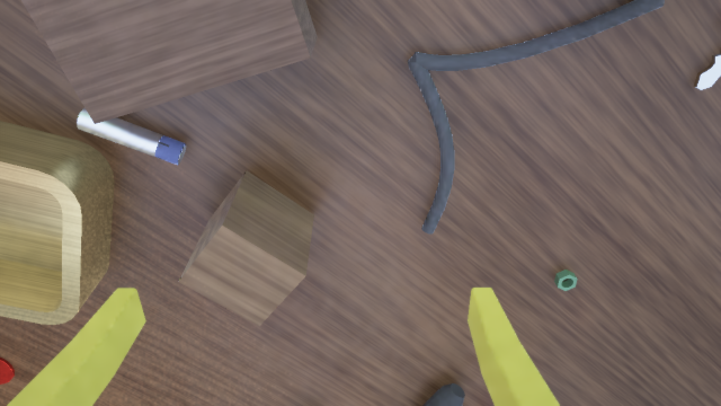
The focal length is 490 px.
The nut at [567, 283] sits 10 in from the camera.
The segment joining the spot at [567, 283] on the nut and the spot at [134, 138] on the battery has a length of 9 in.
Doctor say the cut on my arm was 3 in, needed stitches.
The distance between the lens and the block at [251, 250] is 8 in.
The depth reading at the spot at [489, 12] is 8 in.
